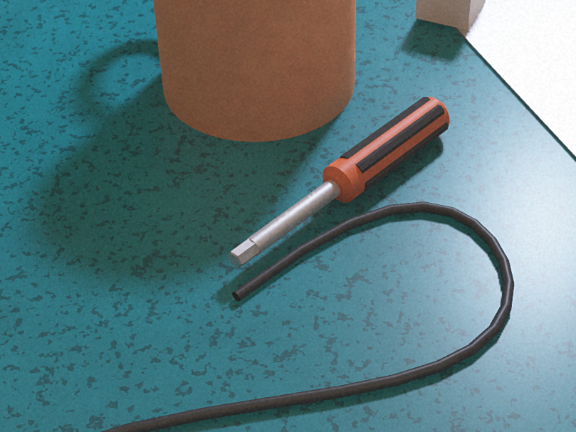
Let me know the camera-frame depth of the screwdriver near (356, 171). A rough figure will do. About 50 cm.
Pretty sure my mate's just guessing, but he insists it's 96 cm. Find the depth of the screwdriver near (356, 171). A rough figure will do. Looks like 50 cm.
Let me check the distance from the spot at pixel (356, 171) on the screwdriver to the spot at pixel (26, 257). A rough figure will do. Just about 14 cm.
